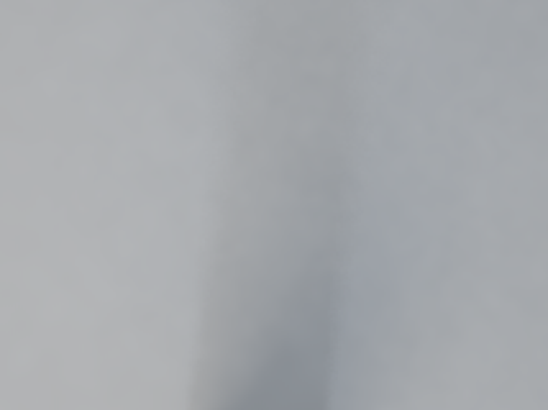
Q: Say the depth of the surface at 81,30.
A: 28.2 cm, roughly.
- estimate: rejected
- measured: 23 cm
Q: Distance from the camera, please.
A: The depth is 23 cm.
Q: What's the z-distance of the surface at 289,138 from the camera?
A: The camera is 22.5 cm from the surface at 289,138.
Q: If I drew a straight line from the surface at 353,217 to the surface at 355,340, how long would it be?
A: 3.5 cm
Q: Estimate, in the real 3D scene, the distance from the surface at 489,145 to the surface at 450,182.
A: 1.7 cm
